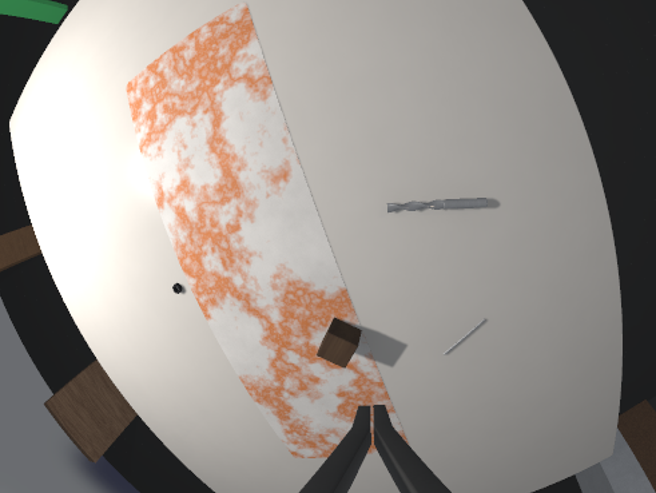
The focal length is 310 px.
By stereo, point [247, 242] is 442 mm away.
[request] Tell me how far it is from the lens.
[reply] 442 mm
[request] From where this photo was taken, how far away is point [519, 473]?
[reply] 468 mm
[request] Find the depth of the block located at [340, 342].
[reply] 402 mm
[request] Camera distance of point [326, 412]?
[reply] 503 mm
